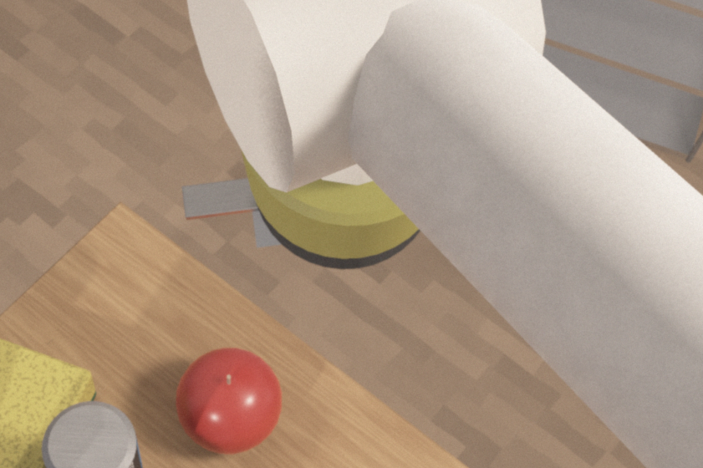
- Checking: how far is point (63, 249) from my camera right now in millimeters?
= 1773
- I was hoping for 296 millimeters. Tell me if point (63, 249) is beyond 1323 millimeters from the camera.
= yes
